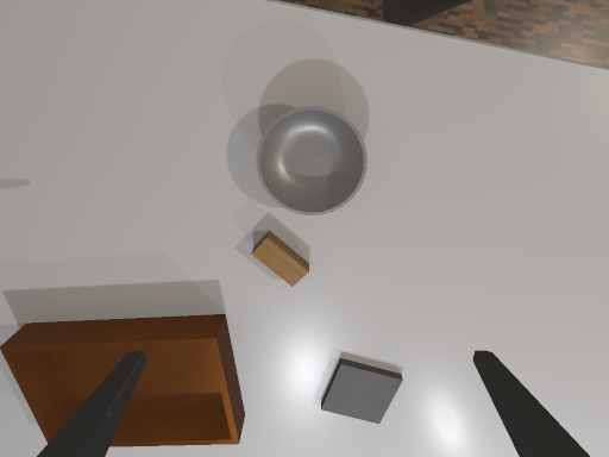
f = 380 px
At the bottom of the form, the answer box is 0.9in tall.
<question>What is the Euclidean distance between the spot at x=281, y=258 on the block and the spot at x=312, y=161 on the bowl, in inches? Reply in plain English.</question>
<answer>That's roughly 3.9in.</answer>
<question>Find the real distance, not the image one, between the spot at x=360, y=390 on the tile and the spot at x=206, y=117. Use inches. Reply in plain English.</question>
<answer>approx 13.5in</answer>
